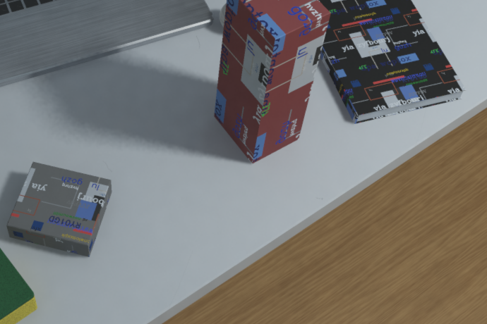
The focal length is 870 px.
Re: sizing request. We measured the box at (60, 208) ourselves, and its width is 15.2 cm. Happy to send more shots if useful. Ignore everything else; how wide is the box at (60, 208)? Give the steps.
Physical size = 15.2 cm (as stated)
No estimate is needed, so the answer is 15.2 cm.
